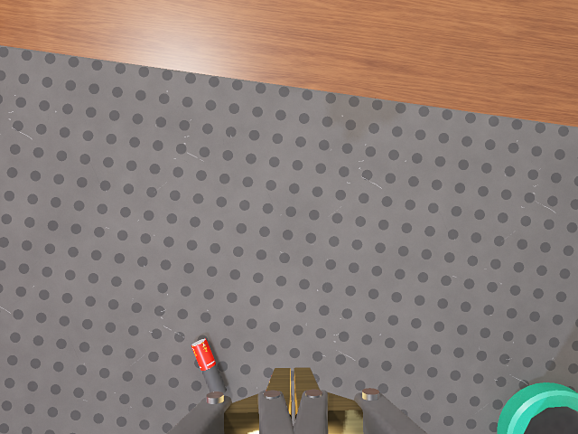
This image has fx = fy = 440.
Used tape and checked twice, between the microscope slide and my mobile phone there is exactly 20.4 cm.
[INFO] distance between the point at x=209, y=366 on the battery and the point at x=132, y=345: 7.5 cm
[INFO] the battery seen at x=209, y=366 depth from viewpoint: 38.6 cm
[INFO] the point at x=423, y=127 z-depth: 39.4 cm
